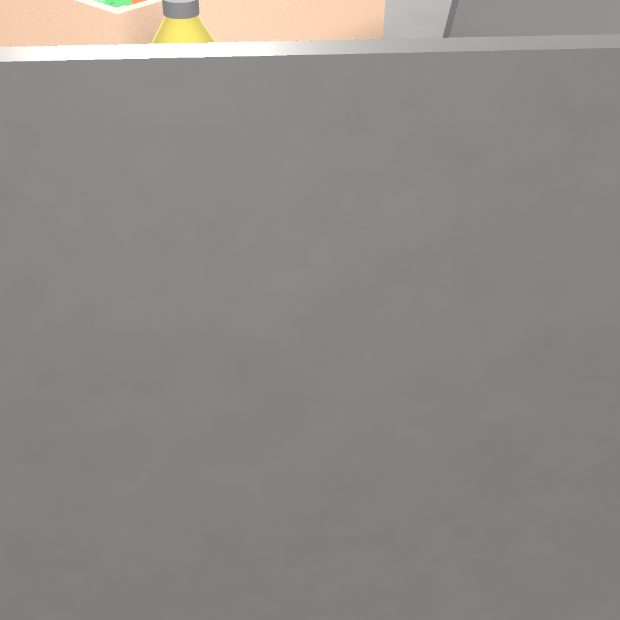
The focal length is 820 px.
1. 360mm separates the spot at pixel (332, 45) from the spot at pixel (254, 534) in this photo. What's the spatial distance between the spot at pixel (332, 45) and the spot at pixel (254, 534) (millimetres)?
360mm.
